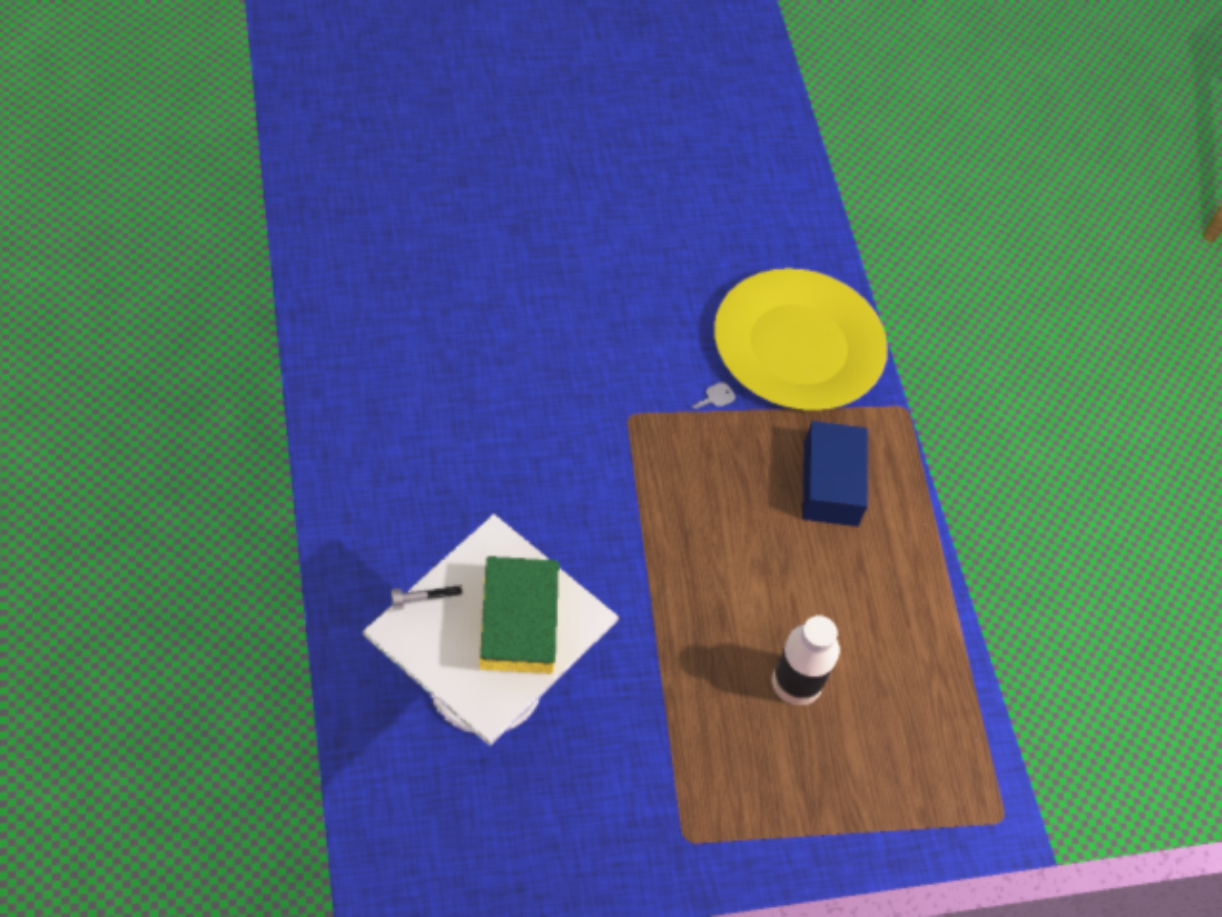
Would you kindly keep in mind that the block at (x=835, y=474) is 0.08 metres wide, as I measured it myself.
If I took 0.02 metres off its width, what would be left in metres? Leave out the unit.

0.06

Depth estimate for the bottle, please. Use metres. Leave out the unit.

2.03

